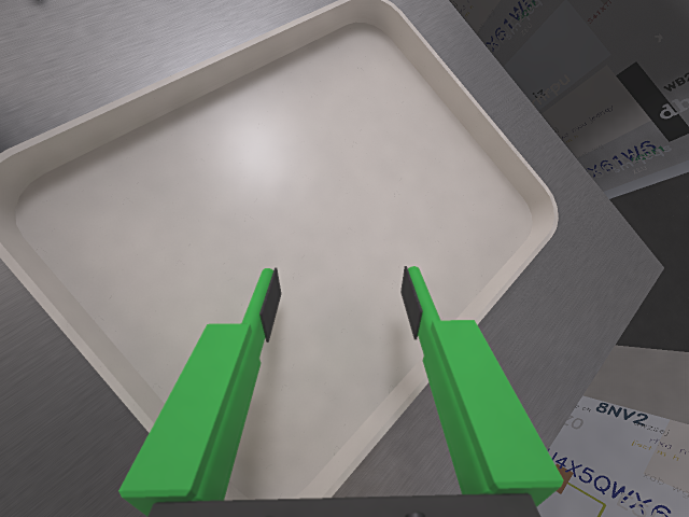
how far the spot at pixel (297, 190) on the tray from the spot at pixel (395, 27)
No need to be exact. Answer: 17cm
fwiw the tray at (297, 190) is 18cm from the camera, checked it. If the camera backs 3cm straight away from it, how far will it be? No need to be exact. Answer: 21cm
